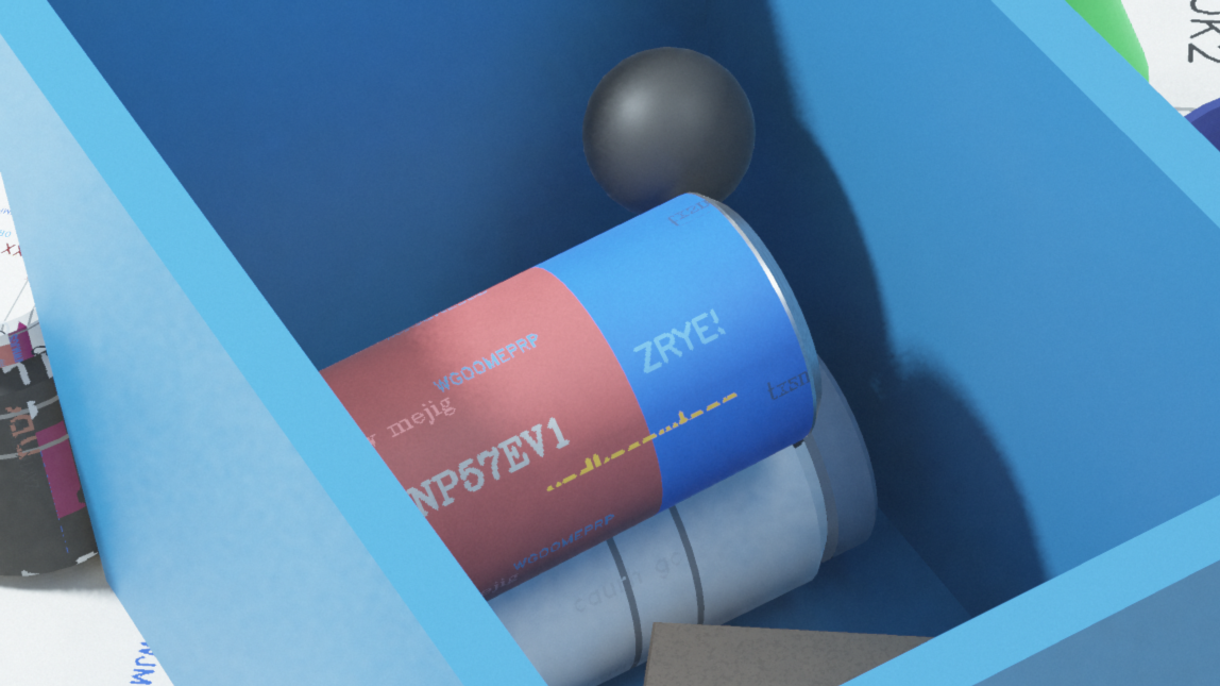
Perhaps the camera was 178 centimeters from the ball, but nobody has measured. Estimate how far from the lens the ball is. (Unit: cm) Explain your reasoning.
True span ~ 4.2 cm
Opposite edges: (582, 141), (752, 115)
Span in the image = sqrt((752 - 582)**2 + (141 - 115)**2) = 172 px
Focal length ~ 3730 px
Depth = focal length * true span / span in the image = 3730 * 4.2 / 172 = 91.1 cm
